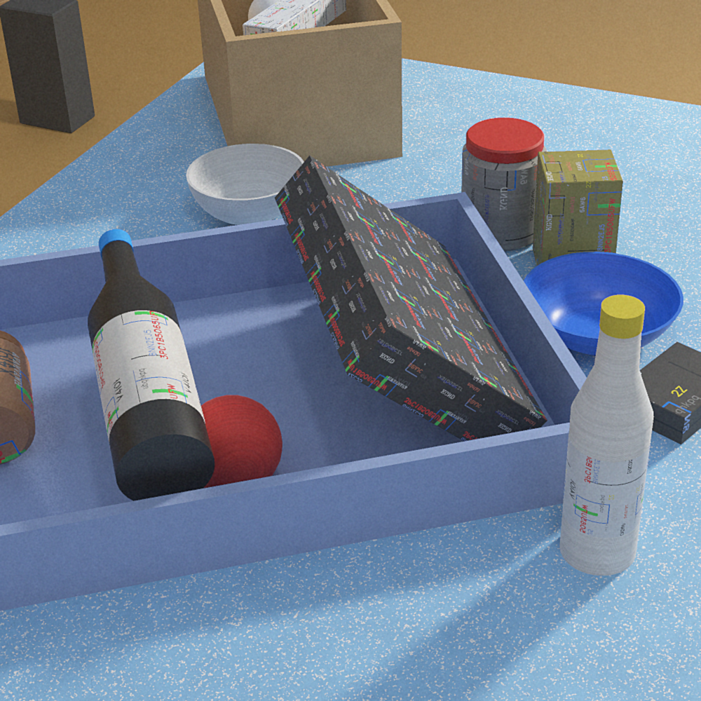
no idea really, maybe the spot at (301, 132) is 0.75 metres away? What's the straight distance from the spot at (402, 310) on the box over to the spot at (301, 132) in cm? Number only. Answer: 54.2
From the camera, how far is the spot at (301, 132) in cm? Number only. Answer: 159.2
